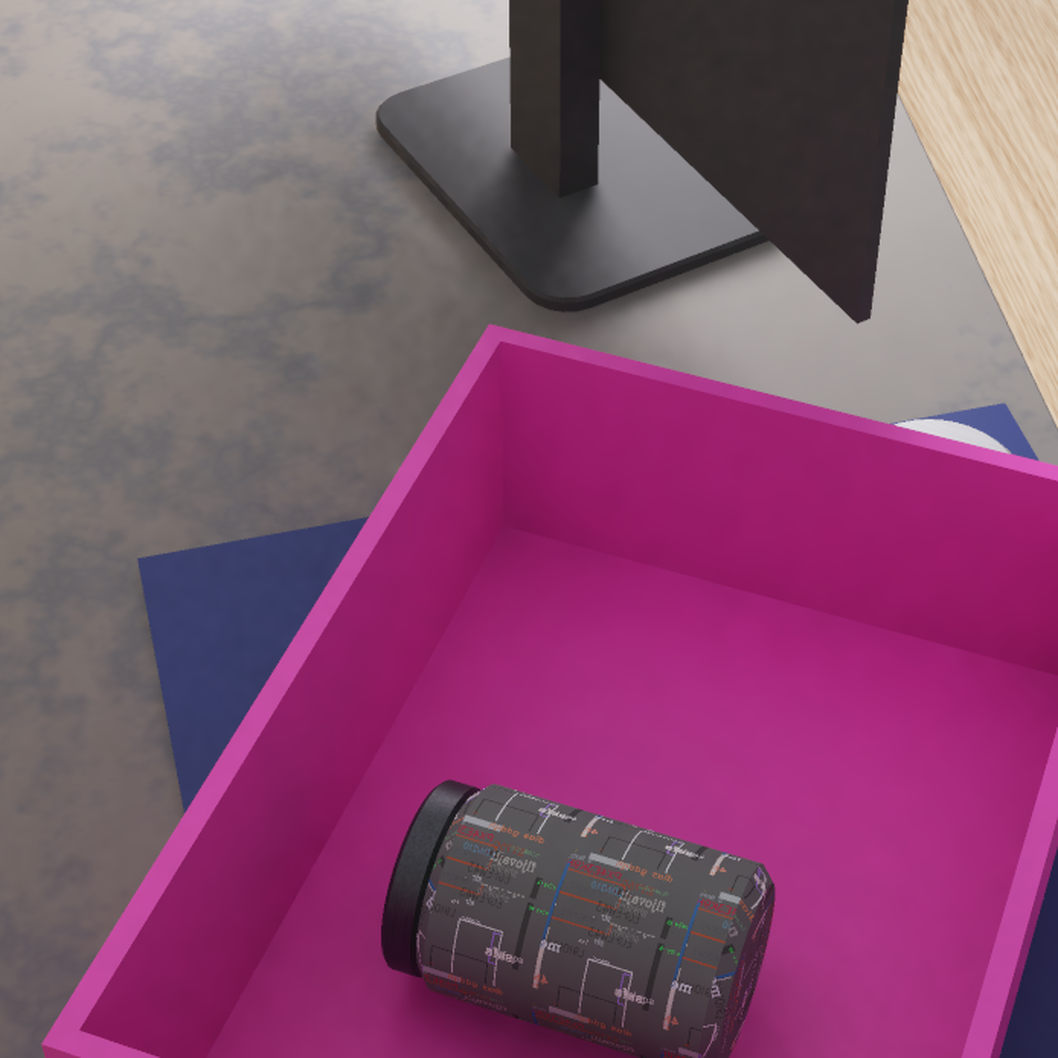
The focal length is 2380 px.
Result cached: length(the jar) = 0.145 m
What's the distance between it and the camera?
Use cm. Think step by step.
Real size = 14.5 cm (from the question)
Opposite edges: (394, 866), (756, 978)
Size in the image = sqrt((756 - 394)^2 + (978 - 866)^2) = 379 px
Distance from the camera = focal length * real size / size in the image = 2380 * 14.5 / 379 = 91.1 cm
